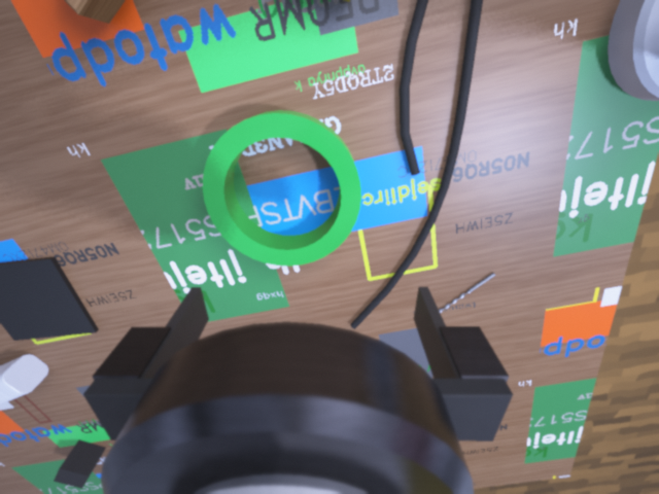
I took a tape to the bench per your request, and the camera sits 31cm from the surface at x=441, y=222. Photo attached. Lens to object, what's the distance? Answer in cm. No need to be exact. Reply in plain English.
Depth: 31cm.
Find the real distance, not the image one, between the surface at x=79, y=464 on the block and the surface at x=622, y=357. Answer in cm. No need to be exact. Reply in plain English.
276cm
